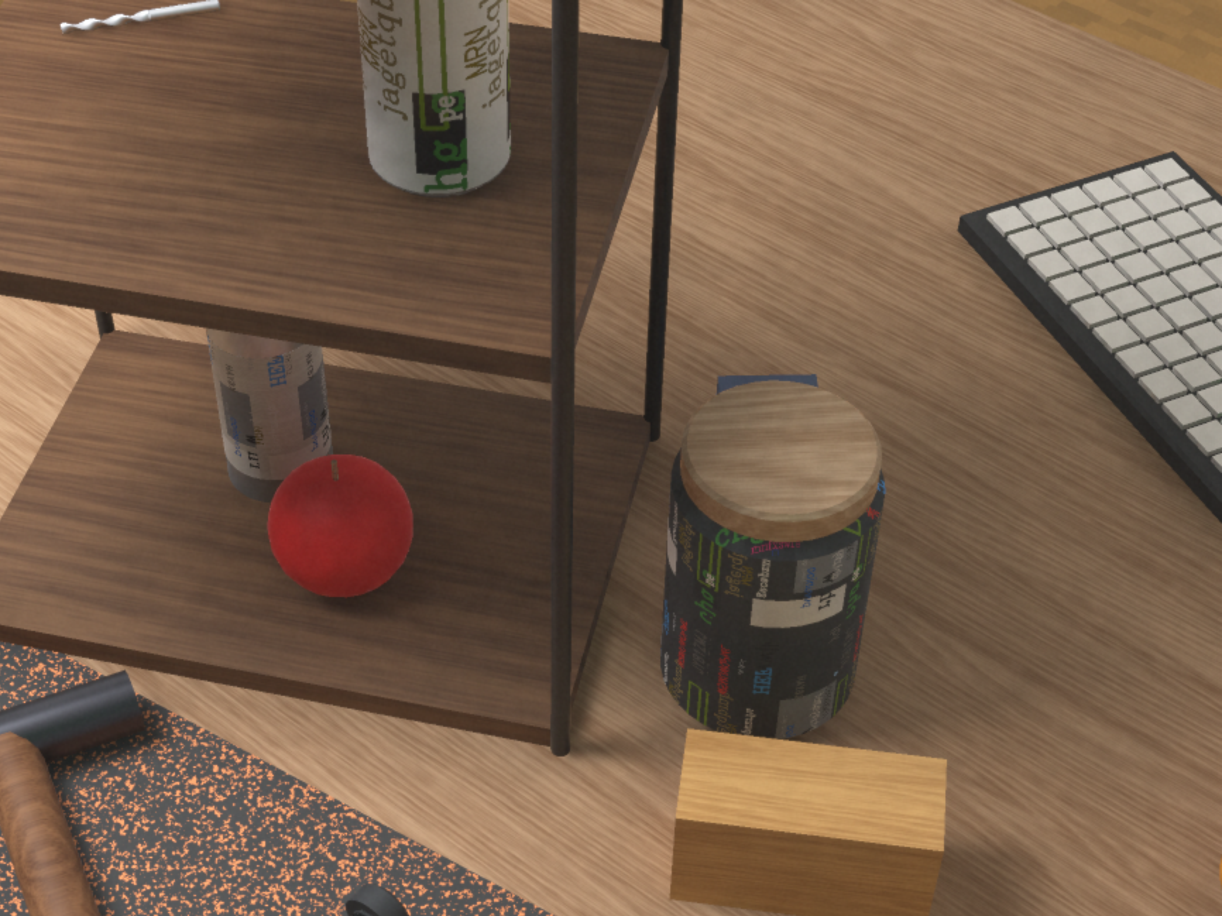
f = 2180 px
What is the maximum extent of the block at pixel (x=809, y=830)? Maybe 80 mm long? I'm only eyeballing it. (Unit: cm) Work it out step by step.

Depth ≈ 80.5 cm
Opposite edges: (676, 813), (943, 846)
Span in pixels = √((943 - 676)² + (846 - 813)²) = 269 px
True span = depth × span in pixels / focal length = 80.5 × 269 / 2180 = 9.9 cm
